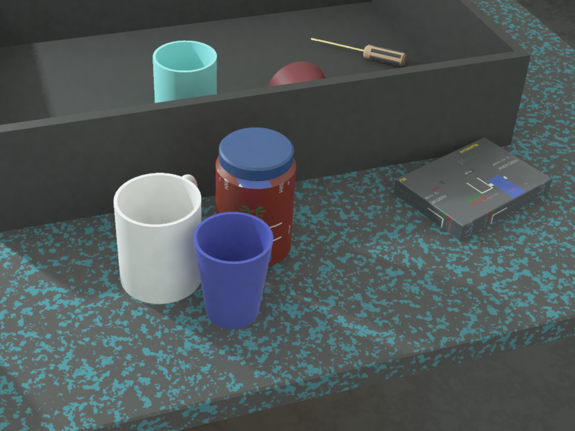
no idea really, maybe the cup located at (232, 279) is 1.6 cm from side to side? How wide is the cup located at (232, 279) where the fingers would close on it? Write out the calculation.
Depth: about 81.9 cm
Endpoints: (197, 263), (265, 276)
Span in pixels = sqrt((265 - 197)^2 + (276 - 263)^2) = 69 px
Focal length: about 940 px
Physical span = depth * span in pixels / focal length = 81.9 * 69 / 940 = 6.0 cm
